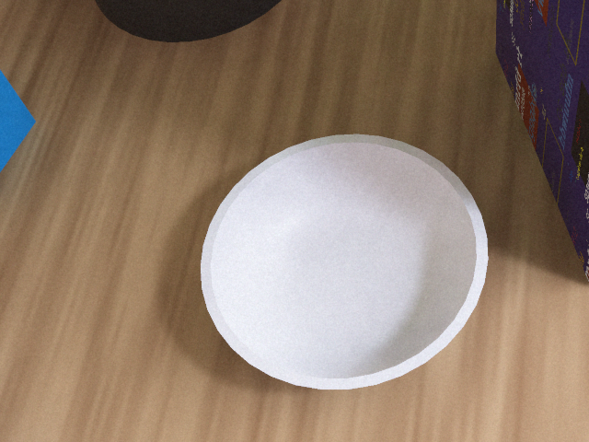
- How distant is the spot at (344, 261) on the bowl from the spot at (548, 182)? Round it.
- Estimated: 7 cm.
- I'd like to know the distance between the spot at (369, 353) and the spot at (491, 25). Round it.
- 13 cm or so.
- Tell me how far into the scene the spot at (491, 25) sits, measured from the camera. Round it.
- Around 31 cm.
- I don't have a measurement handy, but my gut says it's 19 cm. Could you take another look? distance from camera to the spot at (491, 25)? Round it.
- About 31 cm.
